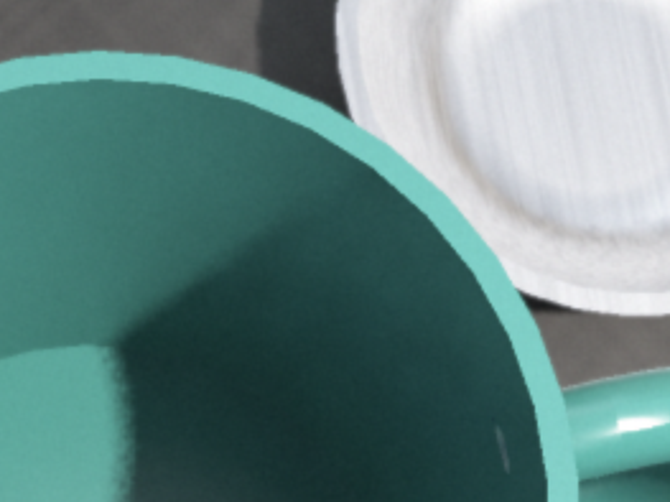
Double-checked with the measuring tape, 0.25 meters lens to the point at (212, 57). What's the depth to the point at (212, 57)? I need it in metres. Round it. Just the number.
0.25
